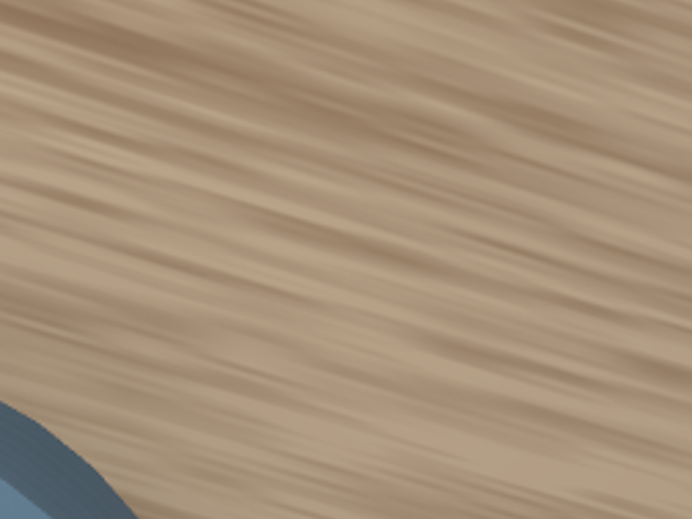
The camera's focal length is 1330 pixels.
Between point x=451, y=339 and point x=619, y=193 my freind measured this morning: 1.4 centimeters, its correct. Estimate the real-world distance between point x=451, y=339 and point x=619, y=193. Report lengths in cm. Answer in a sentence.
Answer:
I get 1.4 centimeters.
